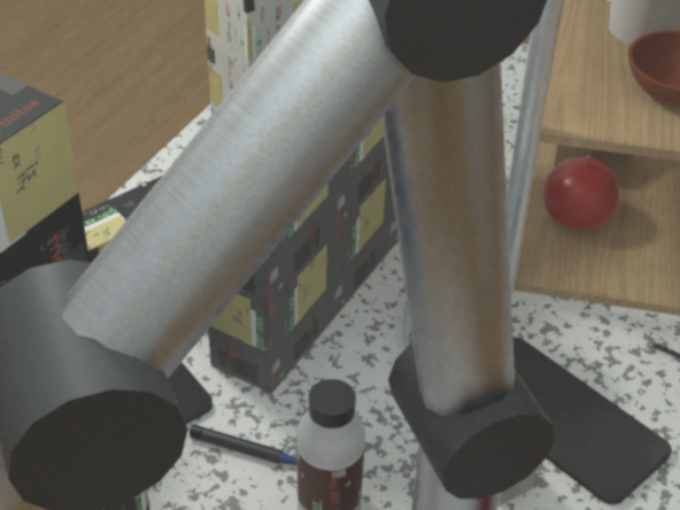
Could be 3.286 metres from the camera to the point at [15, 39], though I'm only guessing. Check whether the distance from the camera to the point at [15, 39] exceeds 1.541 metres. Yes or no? yes
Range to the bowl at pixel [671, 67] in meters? 0.924
